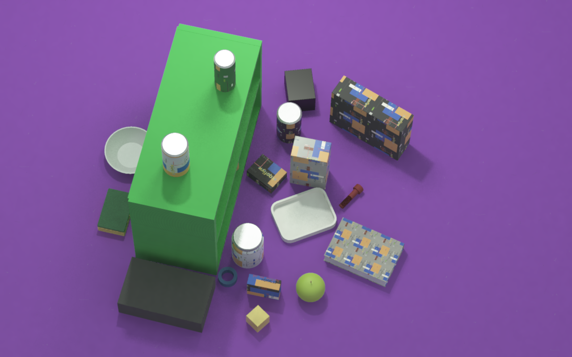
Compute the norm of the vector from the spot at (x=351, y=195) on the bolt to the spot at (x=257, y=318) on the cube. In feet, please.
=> 1.4 feet
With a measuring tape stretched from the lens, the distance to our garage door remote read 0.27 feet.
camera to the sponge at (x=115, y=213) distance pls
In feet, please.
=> 17.2 feet
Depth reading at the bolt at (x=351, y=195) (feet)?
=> 17.3 feet
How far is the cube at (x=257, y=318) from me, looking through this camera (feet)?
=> 16.7 feet
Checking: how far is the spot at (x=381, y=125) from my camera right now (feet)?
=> 17.1 feet
